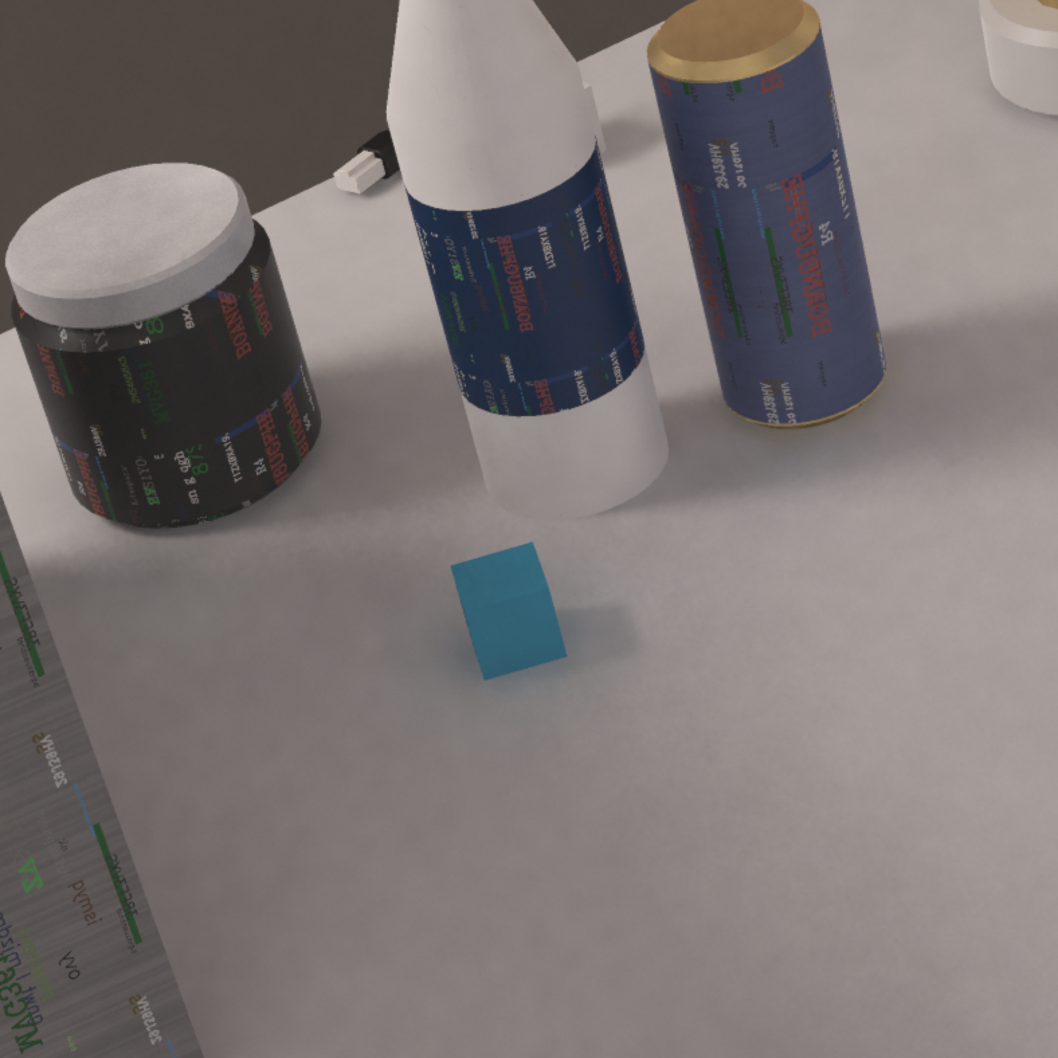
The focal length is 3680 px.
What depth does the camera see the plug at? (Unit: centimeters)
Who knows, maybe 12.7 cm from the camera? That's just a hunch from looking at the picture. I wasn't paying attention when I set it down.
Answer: 136.7 cm
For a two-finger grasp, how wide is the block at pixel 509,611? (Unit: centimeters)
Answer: 2.6 cm
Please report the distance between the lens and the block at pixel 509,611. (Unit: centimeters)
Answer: 109.1 cm
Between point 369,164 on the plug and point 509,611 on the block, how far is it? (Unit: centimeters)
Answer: 32.1 cm
